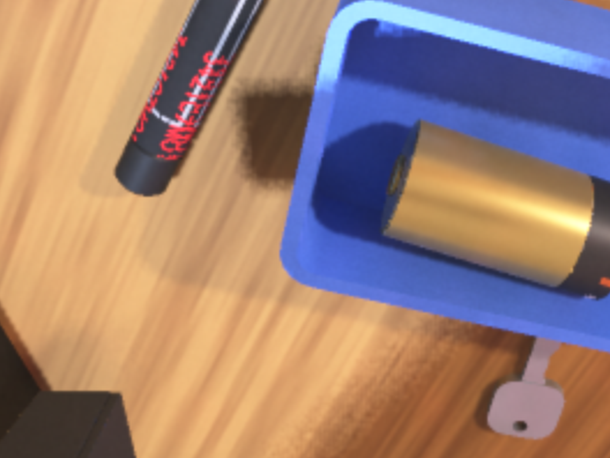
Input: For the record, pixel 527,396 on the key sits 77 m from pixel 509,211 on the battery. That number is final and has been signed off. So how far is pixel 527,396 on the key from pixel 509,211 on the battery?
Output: I think there's been a mix-up: it looks like 77mm, not 77 m.
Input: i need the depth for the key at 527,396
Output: 229mm.
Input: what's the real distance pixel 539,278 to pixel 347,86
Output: 59mm.
